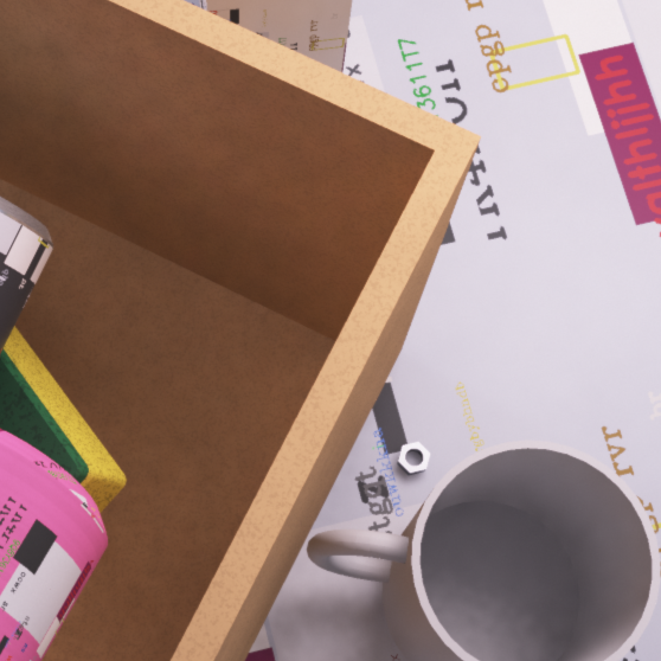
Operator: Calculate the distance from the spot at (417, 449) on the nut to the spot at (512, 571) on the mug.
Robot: Approx. 0.068 meters.
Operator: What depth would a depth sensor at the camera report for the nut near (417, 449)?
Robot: Approx. 0.587 meters.
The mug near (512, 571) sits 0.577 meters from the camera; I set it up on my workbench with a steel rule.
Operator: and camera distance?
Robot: 0.577 meters.
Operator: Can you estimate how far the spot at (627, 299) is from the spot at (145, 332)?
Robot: Approx. 0.228 meters.
